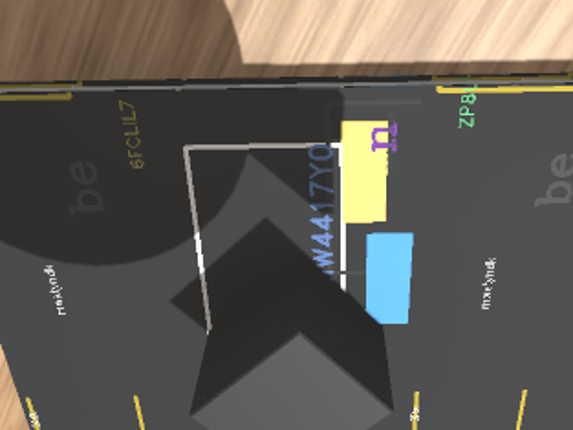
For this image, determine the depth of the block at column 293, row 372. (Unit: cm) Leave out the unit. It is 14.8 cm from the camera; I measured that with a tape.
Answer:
14.8
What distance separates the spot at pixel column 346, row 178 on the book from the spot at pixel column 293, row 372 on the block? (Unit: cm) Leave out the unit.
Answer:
4.8
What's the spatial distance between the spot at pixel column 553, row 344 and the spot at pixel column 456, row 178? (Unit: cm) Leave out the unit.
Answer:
5.9
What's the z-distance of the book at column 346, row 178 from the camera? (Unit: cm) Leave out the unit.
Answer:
16.4
